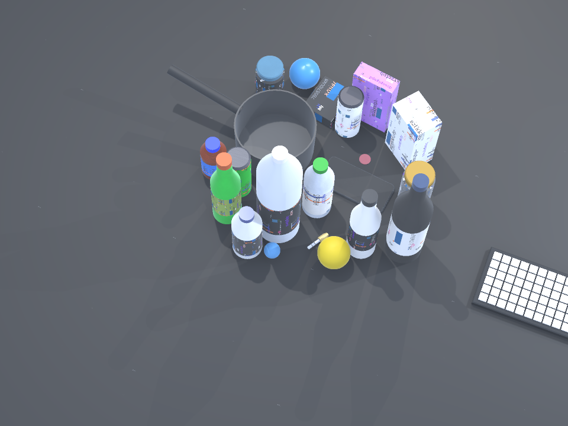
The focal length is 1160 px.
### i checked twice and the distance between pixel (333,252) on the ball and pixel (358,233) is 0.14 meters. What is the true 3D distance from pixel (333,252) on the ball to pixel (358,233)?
0.14 meters

